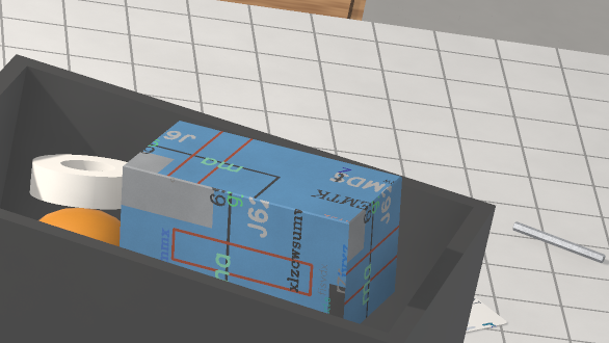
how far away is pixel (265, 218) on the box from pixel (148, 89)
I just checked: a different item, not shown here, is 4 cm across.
It's about 57 cm.
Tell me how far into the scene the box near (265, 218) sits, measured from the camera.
300 cm.
